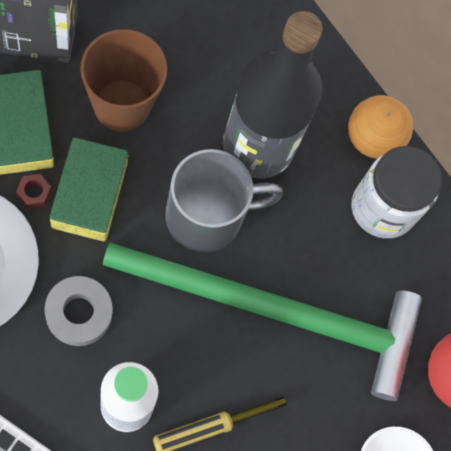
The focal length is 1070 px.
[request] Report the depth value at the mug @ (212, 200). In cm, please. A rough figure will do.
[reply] The distance between the lens and the mug @ (212, 200) is 115 centimetres.
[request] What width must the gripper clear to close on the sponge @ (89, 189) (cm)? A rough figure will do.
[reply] Width-wise, the sponge @ (89, 189) comes in at 6 centimetres.
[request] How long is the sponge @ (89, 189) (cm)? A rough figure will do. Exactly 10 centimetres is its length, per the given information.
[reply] The span of the sponge @ (89, 189) along its longest direction is 10 centimetres.
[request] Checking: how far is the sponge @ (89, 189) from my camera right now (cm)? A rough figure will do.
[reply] The sponge @ (89, 189) is at a depth of 113 centimetres.
